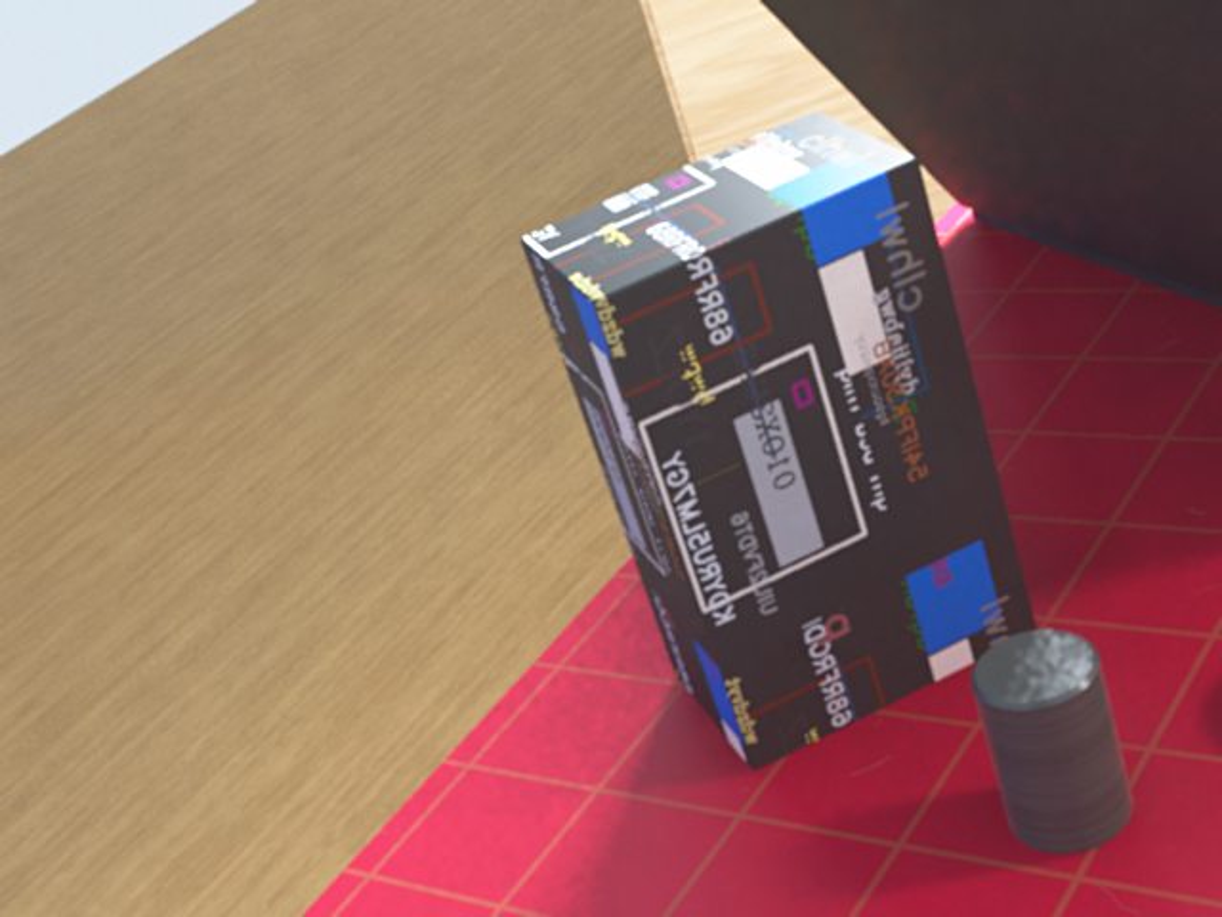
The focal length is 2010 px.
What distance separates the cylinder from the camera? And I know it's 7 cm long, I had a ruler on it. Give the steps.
Actual size = 7.0 cm (given)
Endpoints: (1025, 632), (1080, 851)
Size in the image = √((1080 − 1025)² + (851 − 632)²) = 226 px
Depth = focal length × actual size ÷ size in the image = 2010 × 7.0 ÷ 226 = 62.3 cm
